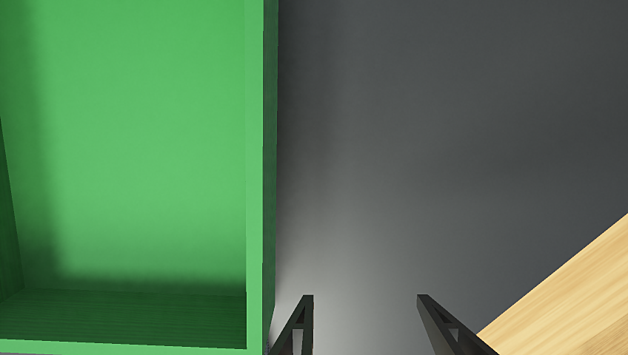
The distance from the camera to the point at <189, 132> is 20 cm.
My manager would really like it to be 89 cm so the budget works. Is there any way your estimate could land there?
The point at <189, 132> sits 20 cm from the camera.
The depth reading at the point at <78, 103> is 20 cm.
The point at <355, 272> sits 22 cm from the camera.
